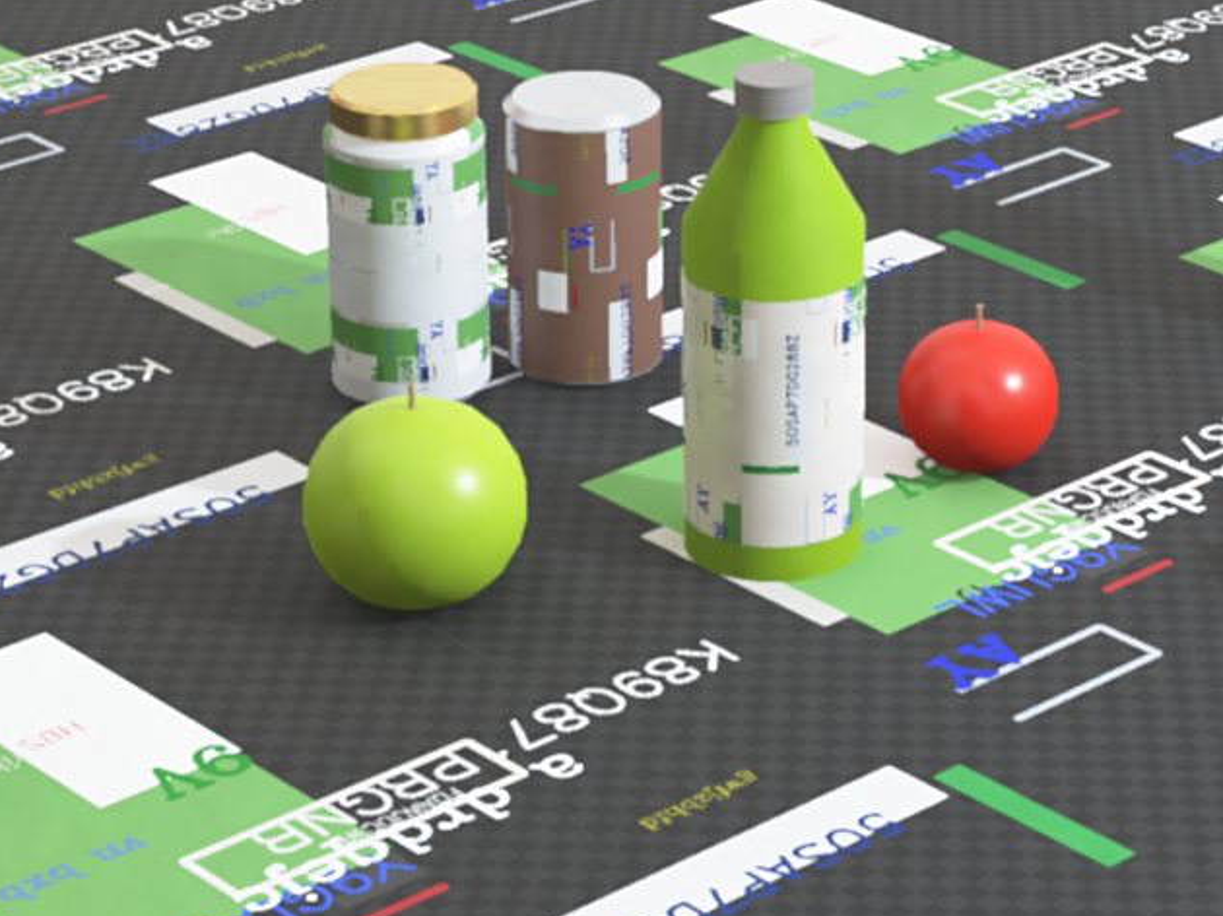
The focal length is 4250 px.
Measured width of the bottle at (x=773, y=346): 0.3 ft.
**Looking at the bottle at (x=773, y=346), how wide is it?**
0.3 ft

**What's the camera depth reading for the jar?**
7.6 ft

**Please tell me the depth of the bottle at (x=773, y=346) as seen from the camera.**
7 ft

